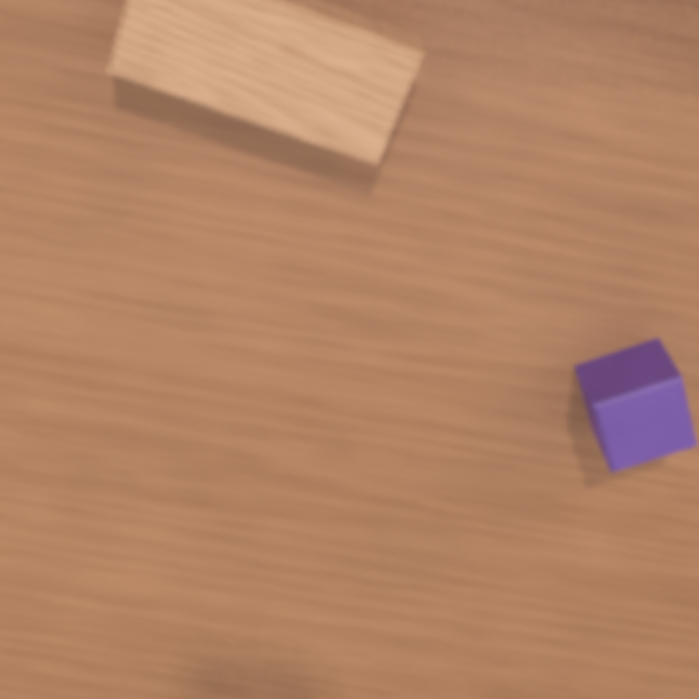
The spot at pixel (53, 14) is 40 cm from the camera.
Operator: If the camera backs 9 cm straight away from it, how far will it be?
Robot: That would be 49 cm.
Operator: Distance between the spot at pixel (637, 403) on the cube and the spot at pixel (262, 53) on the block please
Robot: Straight line: 18.8 cm.
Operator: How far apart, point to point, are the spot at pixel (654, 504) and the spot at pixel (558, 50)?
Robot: I get 20.1 cm.
